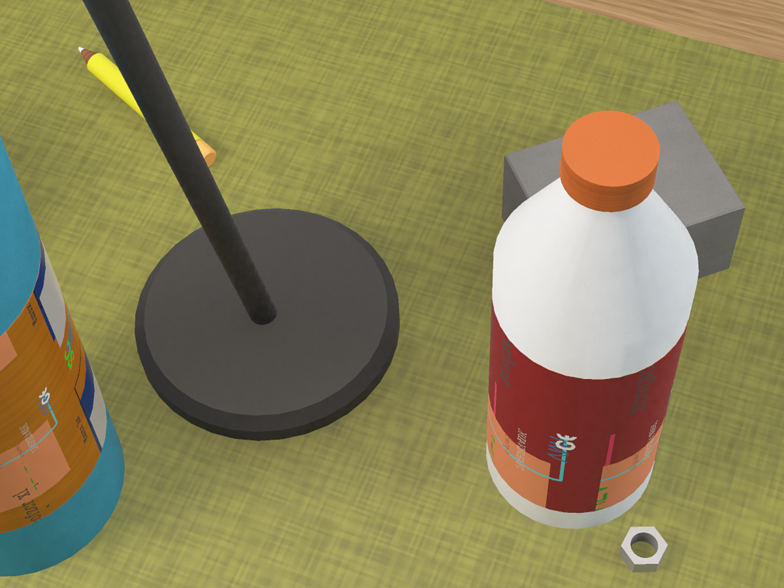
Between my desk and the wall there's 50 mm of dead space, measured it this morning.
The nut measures 16 mm across.
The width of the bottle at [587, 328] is 67 mm.
